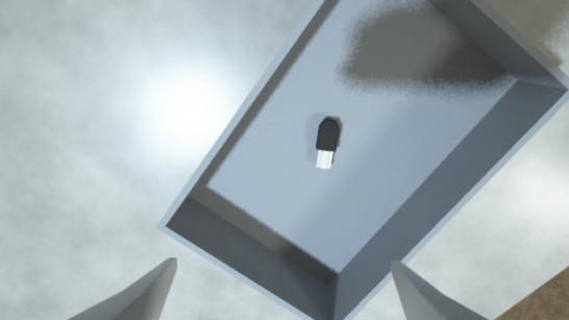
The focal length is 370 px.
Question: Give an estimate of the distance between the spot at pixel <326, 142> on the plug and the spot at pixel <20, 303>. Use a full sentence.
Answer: As the crow flies, the spot at pixel <326, 142> on the plug to the spot at pixel <20, 303> is 344 millimeters.

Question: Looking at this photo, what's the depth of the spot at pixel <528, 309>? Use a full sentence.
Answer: The camera is separated from the spot at pixel <528, 309> by 627 millimeters.

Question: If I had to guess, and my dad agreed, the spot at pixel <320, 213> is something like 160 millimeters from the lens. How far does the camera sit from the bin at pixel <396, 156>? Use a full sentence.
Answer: The camera sees the bin at pixel <396, 156> at a depth of 308 millimeters.

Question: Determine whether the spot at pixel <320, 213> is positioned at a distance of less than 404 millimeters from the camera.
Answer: Yes

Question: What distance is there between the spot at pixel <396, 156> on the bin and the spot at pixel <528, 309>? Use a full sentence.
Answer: Going straight from the spot at pixel <396, 156> on the bin to the spot at pixel <528, 309> covers 526 millimeters.

